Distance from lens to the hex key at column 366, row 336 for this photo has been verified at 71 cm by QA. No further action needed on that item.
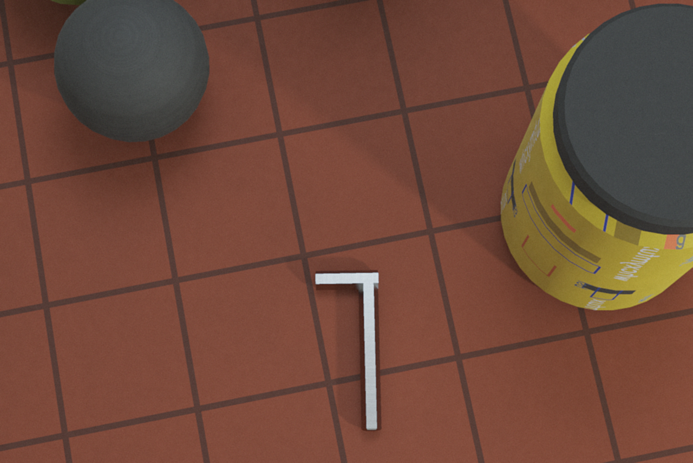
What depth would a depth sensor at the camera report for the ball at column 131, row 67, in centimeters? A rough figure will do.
67
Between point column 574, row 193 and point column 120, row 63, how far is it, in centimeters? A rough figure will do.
24
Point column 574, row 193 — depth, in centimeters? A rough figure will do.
58
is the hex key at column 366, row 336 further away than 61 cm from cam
yes
